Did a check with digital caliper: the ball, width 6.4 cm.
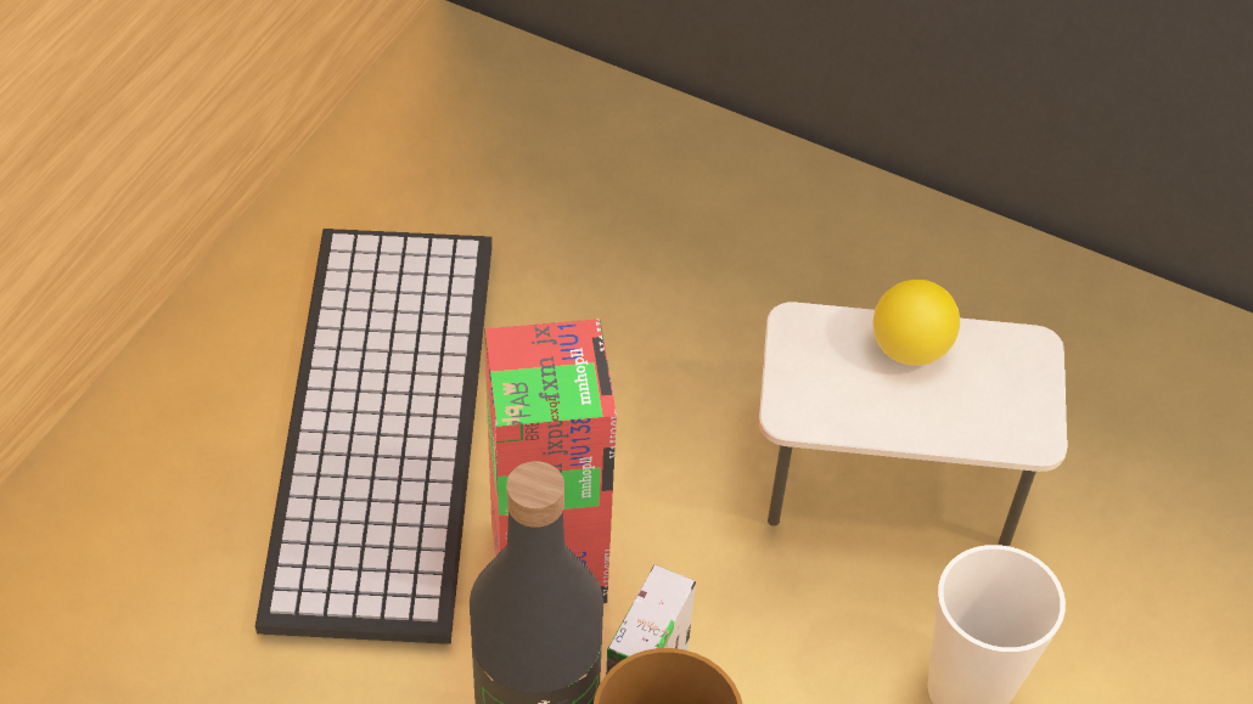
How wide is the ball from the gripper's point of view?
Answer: 6.4 cm
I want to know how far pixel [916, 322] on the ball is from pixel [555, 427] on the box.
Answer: ~30.7 cm
